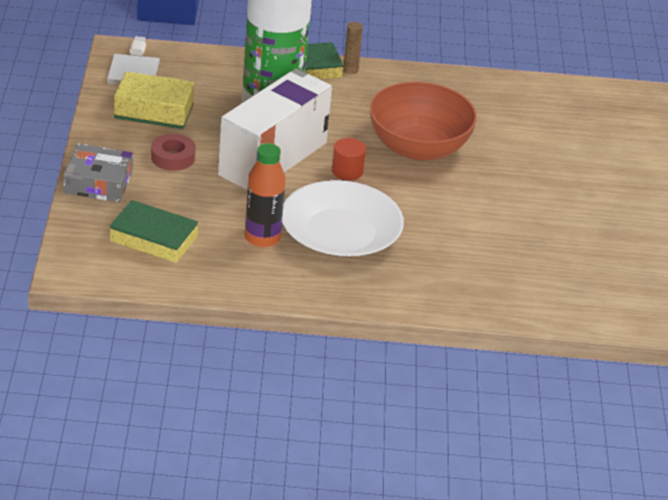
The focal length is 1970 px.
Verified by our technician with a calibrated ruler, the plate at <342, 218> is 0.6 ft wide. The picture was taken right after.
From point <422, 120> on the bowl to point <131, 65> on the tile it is 1.7 ft.
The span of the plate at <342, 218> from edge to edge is 0.6 ft.
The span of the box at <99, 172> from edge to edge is 0.3 ft.
